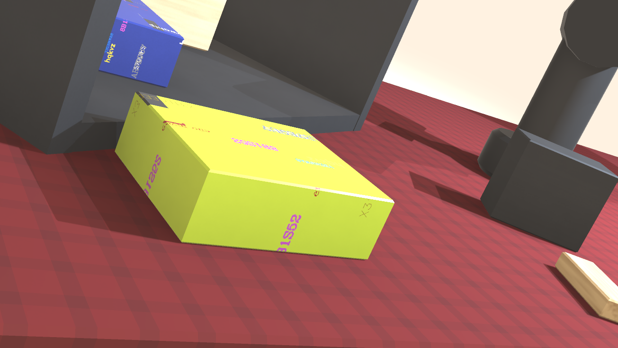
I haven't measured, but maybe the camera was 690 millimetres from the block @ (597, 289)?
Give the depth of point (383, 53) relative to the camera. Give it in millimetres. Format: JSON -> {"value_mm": 526}
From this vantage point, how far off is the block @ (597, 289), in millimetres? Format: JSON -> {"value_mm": 374}
